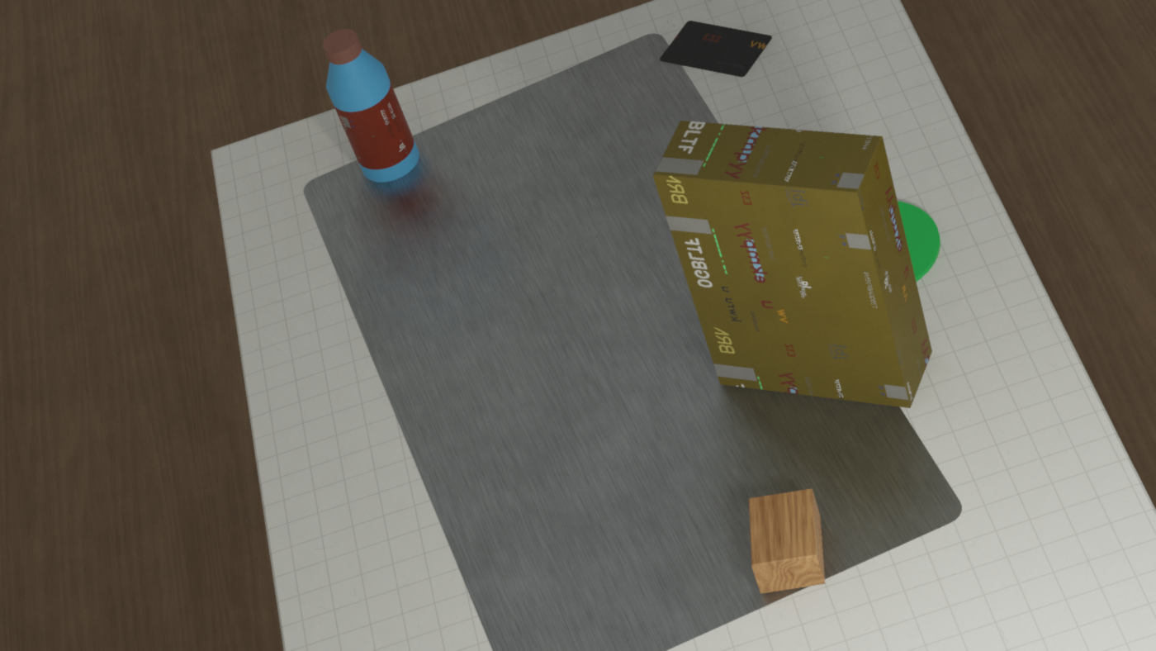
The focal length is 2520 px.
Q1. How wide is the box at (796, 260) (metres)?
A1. 0.16 m

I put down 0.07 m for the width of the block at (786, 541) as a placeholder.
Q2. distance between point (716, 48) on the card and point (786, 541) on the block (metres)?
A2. 0.58 m

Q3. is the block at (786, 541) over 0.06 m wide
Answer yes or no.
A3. no

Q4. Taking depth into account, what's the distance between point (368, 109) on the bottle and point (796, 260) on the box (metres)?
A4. 0.5 m

